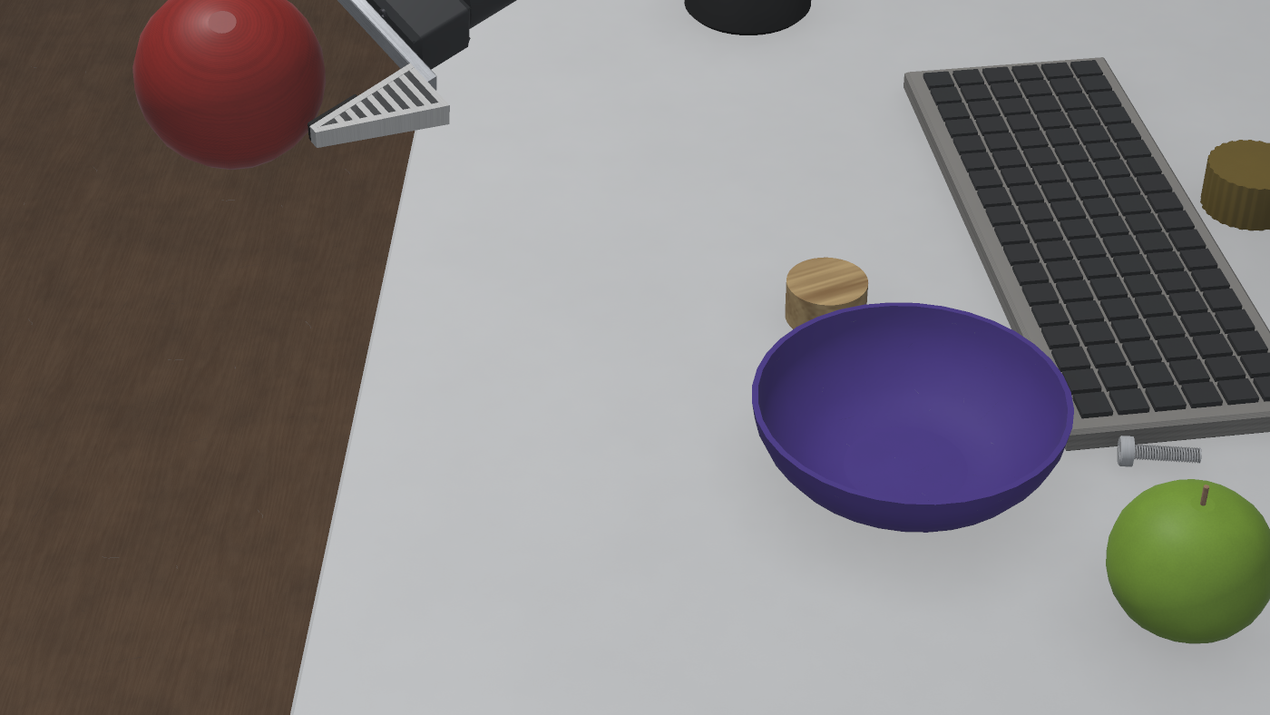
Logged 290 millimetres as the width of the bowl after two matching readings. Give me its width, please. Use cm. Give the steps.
Real size = 29.0 cm (from the question)
No estimate is needed, so the answer is 29.0 cm.
